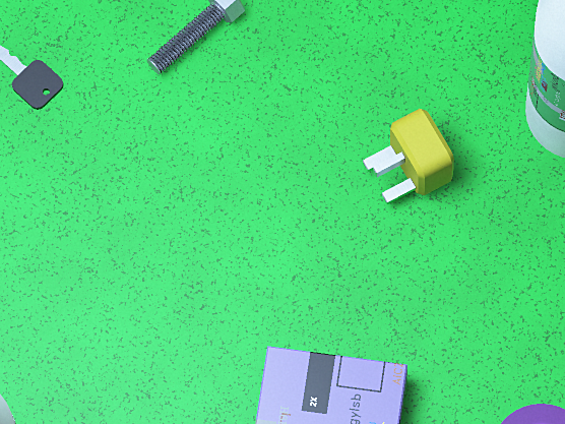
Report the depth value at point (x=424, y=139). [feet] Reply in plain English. Close to 5.7 feet.
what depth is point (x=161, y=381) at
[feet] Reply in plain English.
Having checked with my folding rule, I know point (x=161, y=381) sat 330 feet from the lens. It looks closer to 5.7 feet, so I'd double-check that 330 feet.
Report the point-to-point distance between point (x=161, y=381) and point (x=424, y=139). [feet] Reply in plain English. roughly 0.6 feet
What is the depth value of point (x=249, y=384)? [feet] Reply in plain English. 5.7 feet.
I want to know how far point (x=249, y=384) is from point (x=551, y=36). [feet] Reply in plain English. About 0.9 feet apart.
